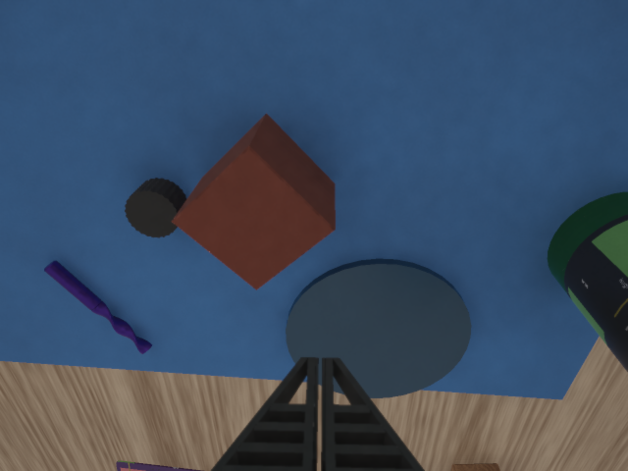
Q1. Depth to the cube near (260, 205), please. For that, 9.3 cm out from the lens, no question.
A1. 9.3 cm

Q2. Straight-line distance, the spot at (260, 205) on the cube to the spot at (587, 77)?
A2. approximately 8.8 cm

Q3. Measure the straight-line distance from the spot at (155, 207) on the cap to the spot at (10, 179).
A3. approximately 4.8 cm

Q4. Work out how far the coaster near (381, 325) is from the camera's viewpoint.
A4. approximately 14.3 cm

